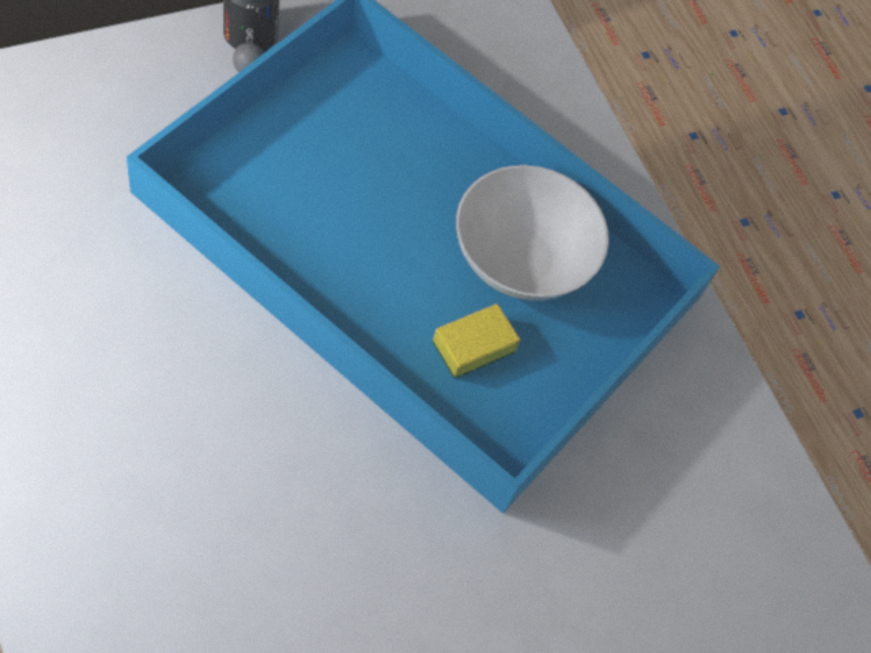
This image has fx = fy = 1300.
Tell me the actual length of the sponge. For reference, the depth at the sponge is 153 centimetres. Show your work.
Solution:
Distance = 153.0 cm (given)
Endpoints: (440, 356), (510, 326)
Size in pixels = sqrt((510 - 440)**2 + (356 - 326)**2) = 76 px
True size = distance * size in pixels / focal length = 153.0 * 76 / 1300 = 8.9 cm
